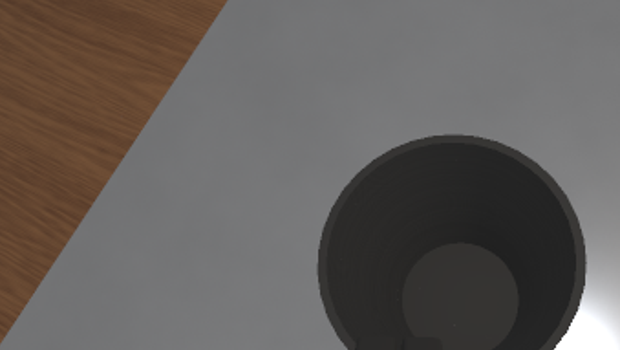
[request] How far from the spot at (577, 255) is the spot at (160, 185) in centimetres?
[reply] 22.7 cm
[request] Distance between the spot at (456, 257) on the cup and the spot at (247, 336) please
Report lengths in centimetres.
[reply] 10.8 cm
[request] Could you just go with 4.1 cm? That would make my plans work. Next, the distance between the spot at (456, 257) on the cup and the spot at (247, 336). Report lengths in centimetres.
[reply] 10.8 cm
